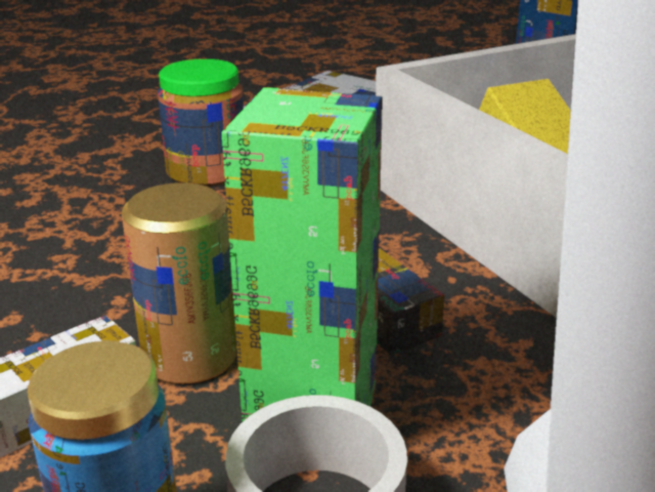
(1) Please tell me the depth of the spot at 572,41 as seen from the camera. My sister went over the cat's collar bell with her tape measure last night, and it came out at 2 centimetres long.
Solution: 87.1 centimetres or so.
